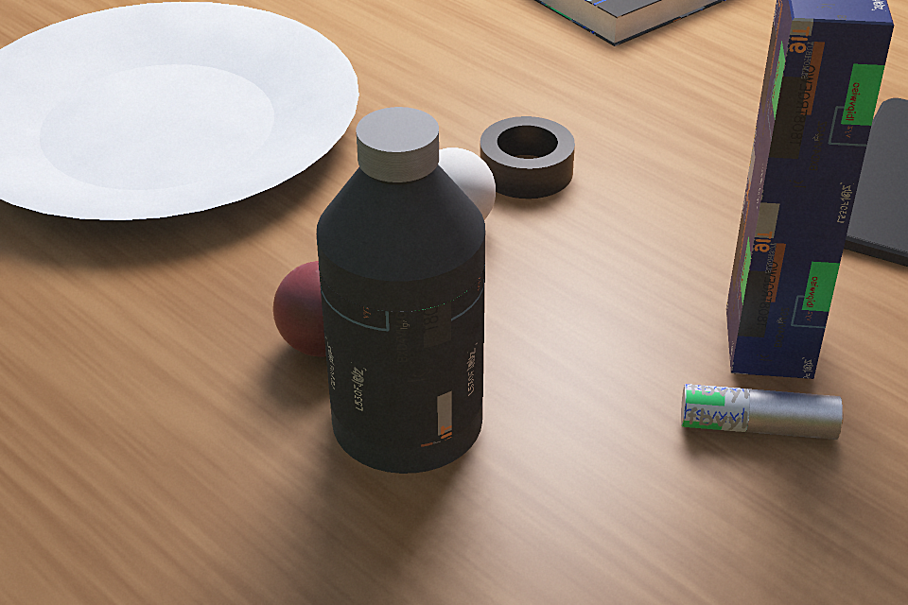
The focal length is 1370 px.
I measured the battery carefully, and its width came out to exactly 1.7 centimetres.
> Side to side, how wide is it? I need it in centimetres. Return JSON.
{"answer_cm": 1.7}
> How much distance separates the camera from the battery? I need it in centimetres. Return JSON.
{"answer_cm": 55.8}
